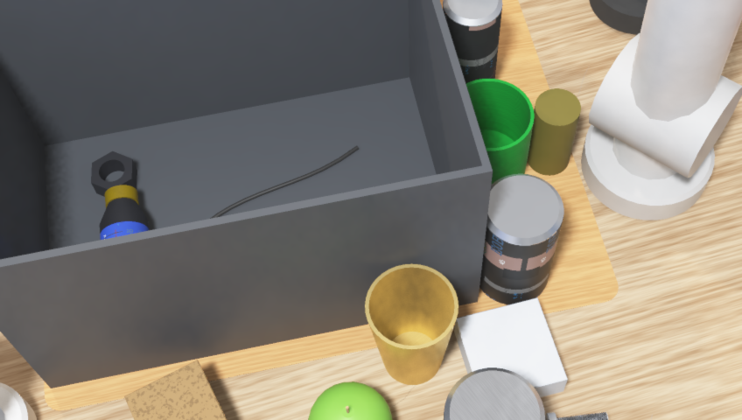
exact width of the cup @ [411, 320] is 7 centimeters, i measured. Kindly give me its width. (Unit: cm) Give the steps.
Actual size = 7.0 cm, as given
Answer: 7.0 cm
